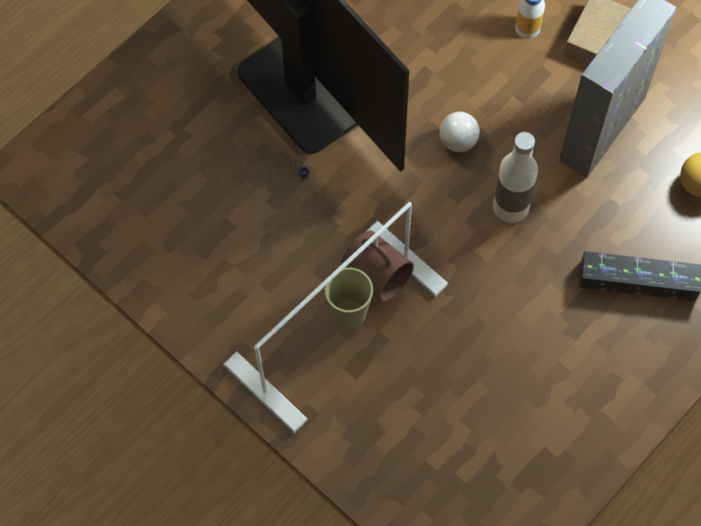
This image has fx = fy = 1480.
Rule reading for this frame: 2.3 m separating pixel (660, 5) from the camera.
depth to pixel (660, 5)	2.3 m
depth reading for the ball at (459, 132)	2.5 m
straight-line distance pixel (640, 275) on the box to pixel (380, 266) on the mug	0.4 m
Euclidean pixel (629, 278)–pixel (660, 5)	0.4 m
